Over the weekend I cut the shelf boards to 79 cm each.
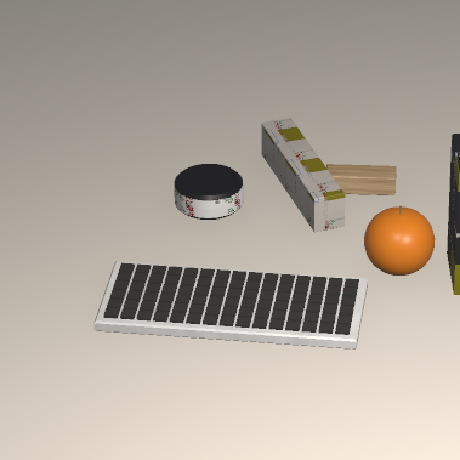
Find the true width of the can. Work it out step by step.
Distance ≈ 300.5 cm
Edges: (175, 191), (242, 191)
Span in the image = 242 - 175 = 67 px
Focal length ≈ 2450 px
True span = distance * span in the image / focal length = 300.5 * 67 / 2450 = 8.2 cm
